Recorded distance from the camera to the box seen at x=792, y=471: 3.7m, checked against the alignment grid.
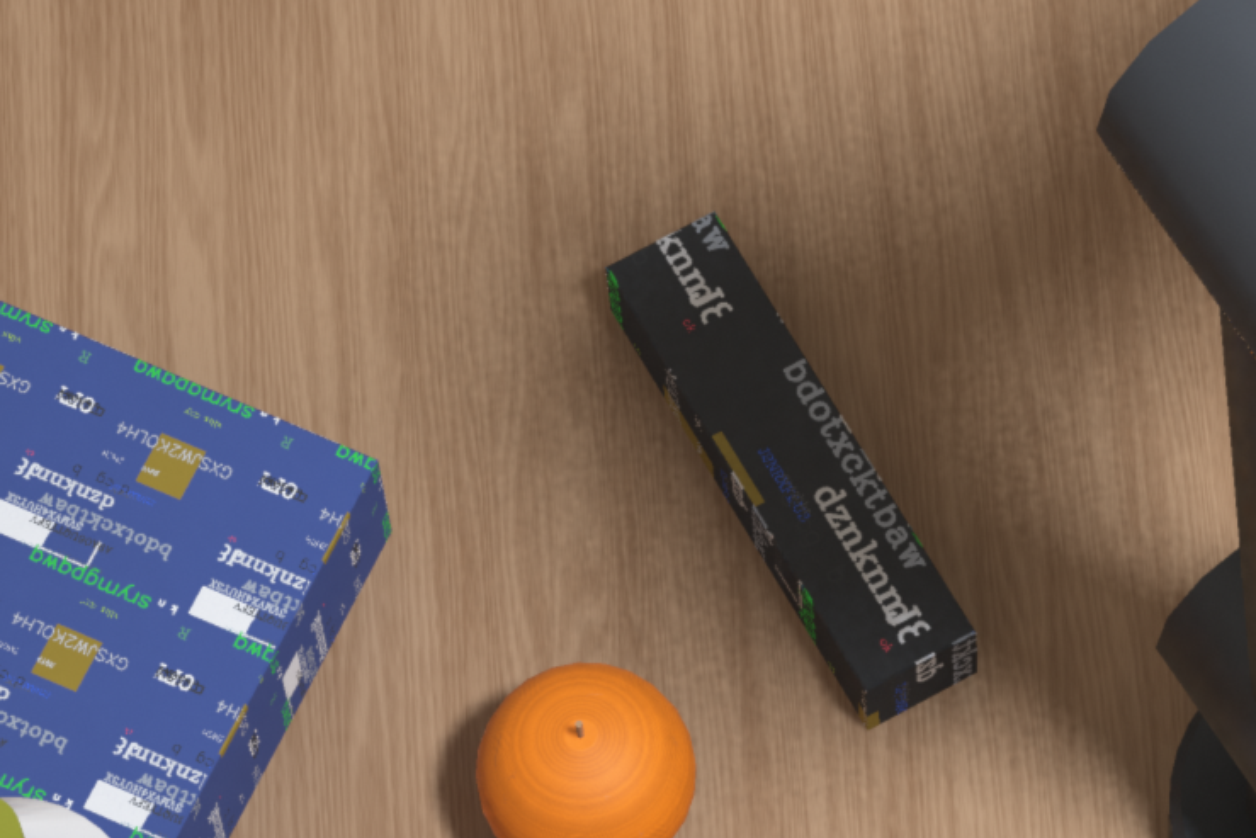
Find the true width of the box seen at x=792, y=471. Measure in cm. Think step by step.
Depth = 370.0 cm (as stated)
Opposite edges: (730, 506), (851, 433)
Size in the image = √((851 − 730)² + (506 − 433)²) = 141 px
Focal length ≈ 8050 px
Actual size = depth × size in the image ÷ focal length = 370.0 × 141 ÷ 8050 = 6.5 cm
